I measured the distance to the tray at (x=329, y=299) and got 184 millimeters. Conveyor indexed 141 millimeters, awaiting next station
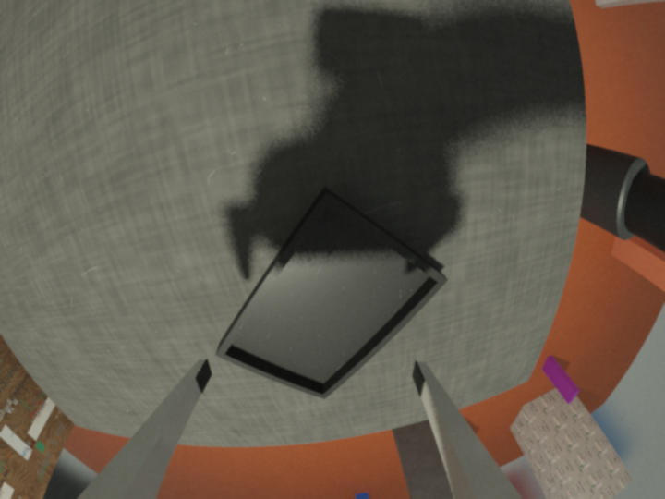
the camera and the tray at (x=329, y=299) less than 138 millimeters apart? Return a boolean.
False
